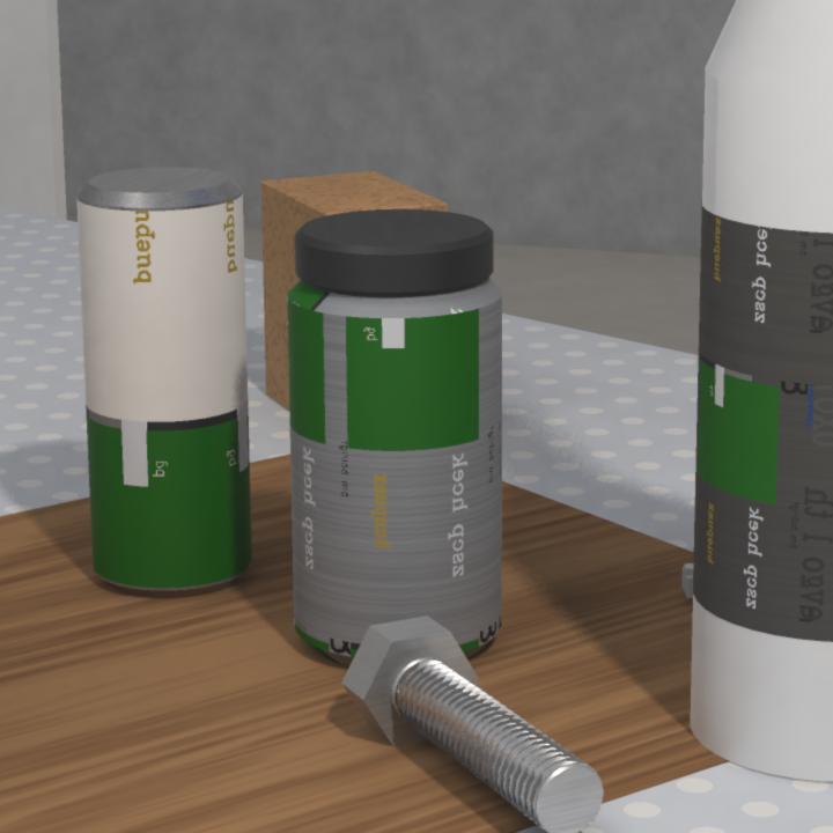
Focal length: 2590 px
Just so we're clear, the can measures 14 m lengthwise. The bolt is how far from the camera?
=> 69.1 cm
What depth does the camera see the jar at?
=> 75 cm
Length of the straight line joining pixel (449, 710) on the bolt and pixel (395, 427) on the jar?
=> 9.6 cm
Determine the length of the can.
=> Roughly 13.9 cm. The 14 m figure must have the wrong number or unit.
